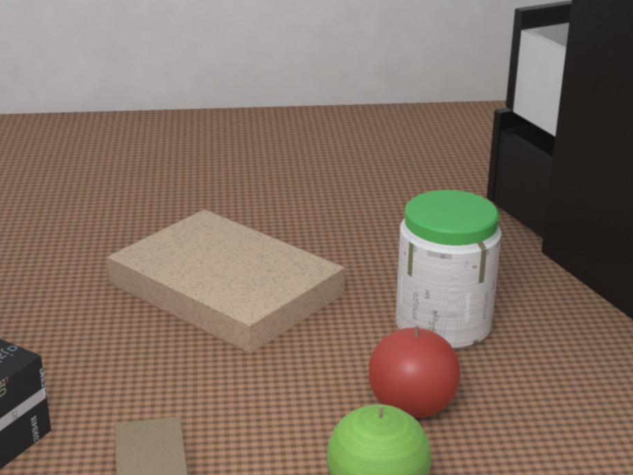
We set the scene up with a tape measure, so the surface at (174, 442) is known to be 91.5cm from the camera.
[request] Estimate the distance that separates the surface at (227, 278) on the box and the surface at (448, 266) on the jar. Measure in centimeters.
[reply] Approx. 24.8cm
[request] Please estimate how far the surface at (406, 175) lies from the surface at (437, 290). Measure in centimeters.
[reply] Approx. 42.4cm
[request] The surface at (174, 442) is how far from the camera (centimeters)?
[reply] 91.5cm
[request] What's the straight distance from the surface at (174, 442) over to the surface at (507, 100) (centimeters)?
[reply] Approx. 61.9cm
